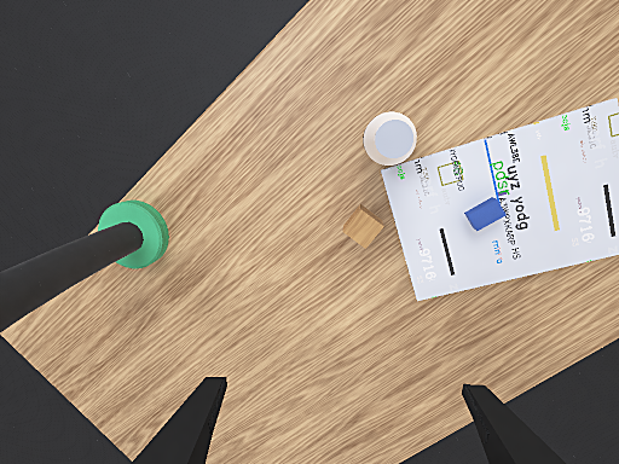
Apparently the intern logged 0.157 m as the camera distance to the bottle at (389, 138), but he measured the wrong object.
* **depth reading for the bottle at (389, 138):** 0.291 m
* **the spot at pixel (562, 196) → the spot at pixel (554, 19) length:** 0.182 m
